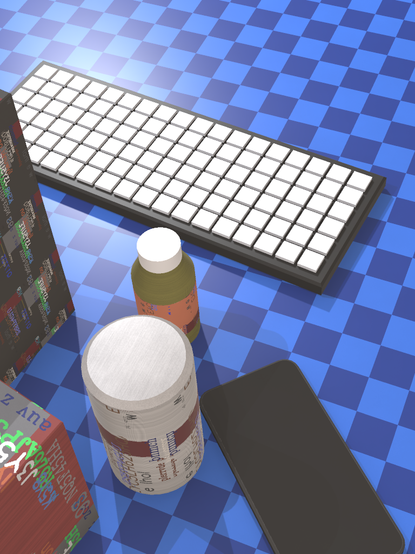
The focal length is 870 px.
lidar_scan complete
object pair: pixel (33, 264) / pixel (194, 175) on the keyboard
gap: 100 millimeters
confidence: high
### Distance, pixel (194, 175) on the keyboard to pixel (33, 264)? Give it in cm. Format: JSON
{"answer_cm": 10}

